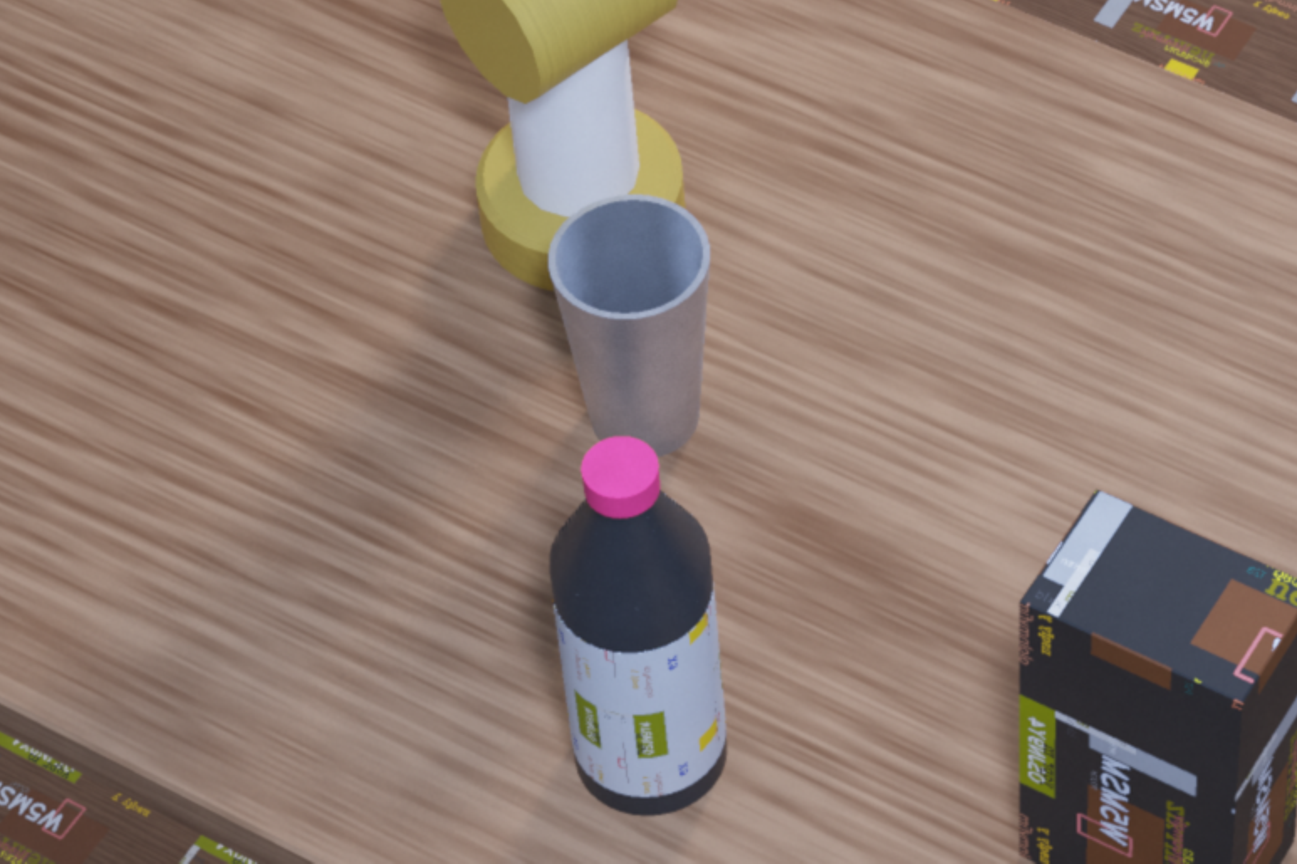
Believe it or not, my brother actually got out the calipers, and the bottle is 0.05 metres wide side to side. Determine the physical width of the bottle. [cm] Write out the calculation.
Physical size ≈ 5.0 cm, as given
Answer: 5.0 cm
